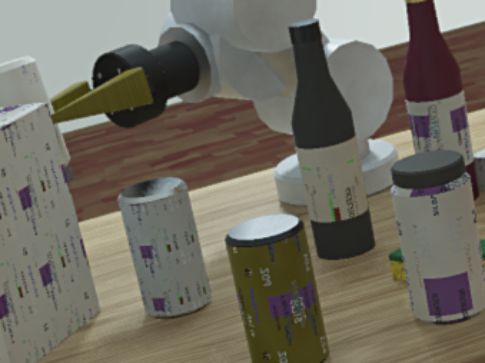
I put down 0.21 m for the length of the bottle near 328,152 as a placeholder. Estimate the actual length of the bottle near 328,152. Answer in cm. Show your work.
Distance from the camera ~ 144.4 cm
Opposite edges: (303, 20), (347, 257)
Apparent size = sqrt((347 - 303)**2 + (257 - 20)**2) = 241 px
Focal length ~ 1500 px
Actual size = distance from the camera * apparent size / focal length = 144.4 * 241 / 1500 = 23.2 cm
